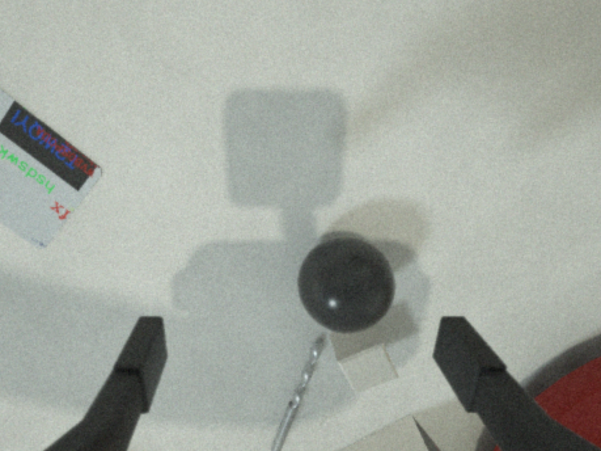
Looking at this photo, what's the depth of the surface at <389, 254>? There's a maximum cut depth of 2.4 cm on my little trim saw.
19 cm.

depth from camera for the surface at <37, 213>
16 cm.

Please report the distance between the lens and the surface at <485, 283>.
20 cm.

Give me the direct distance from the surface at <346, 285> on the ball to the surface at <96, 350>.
15 cm.

